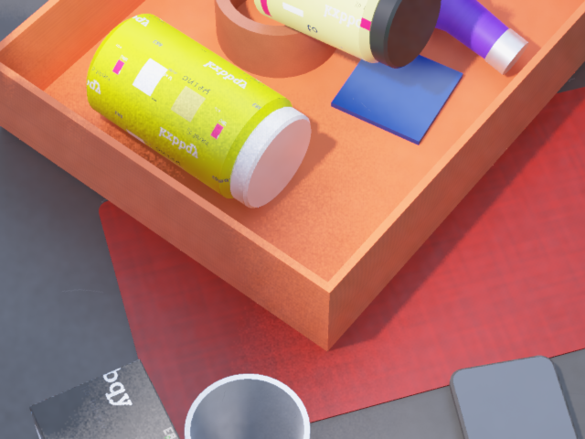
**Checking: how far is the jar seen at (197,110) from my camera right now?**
approx. 102.2 centimetres

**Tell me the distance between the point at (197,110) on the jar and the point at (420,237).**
approx. 17.3 centimetres

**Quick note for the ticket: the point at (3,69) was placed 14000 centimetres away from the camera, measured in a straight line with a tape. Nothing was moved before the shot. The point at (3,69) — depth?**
That 14000 centimetres doesn't fit this picture. I'd estimate 104.4 centimetres.

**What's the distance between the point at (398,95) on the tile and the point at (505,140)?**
approx. 8.7 centimetres

